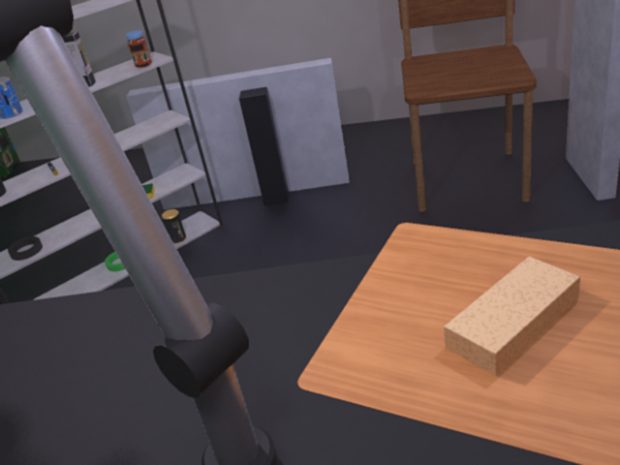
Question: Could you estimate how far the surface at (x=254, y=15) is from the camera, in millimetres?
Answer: 2972

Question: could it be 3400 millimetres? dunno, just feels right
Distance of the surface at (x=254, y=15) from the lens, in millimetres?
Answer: 2972

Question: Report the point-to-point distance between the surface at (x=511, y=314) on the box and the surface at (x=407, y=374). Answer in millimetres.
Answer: 133

